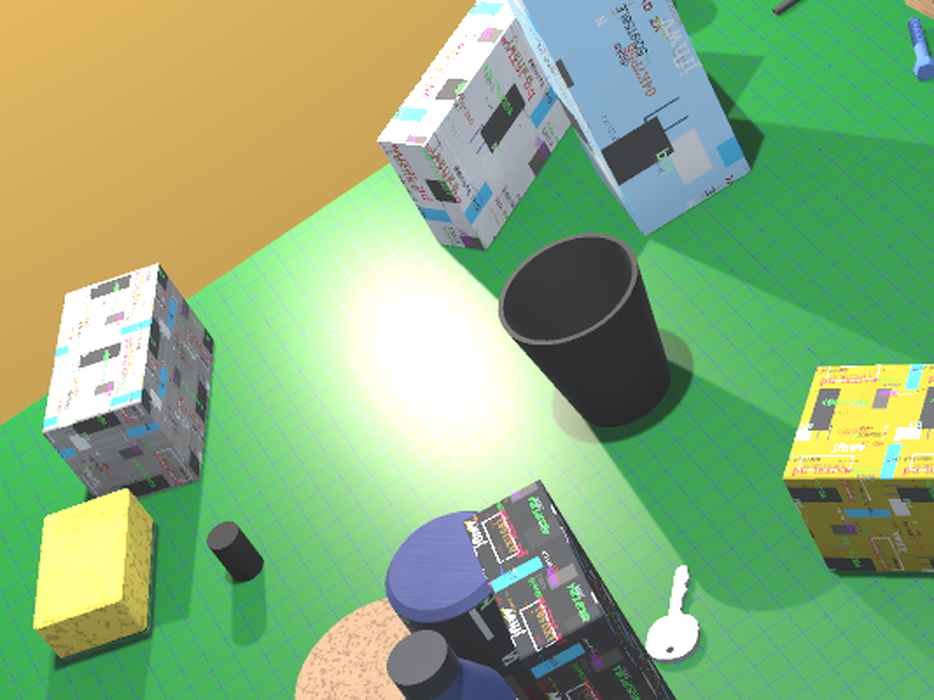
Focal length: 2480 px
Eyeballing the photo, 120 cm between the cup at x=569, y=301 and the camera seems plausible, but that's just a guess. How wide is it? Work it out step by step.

Distance from the camera ≈ 132.8 cm
Opposite edges: (545, 373), (643, 286)
Size in the image = √((643 - 545)² + (373 - 286)²) = 131 px
Actual size = distance from the camera × size in the image / focal length = 132.8 × 131 / 2480 = 7.0 cm
